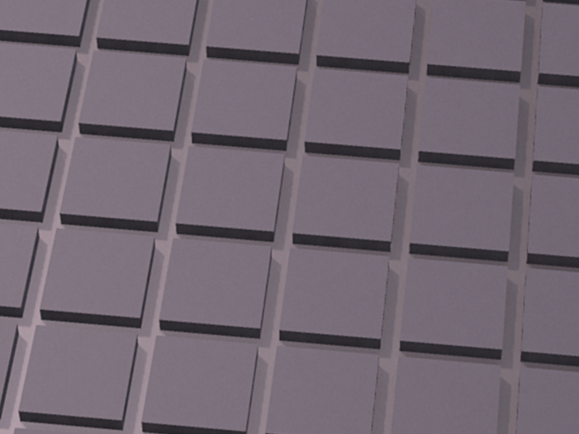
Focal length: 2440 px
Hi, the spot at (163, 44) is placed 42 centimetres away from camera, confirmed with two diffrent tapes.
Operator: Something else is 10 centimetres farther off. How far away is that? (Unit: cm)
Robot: 52 centimetres
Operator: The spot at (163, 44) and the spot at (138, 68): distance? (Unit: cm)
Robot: 0.7 centimetres
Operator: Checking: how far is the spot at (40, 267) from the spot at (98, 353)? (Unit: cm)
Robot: 2.2 centimetres
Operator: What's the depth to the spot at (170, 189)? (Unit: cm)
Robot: 40.4 centimetres
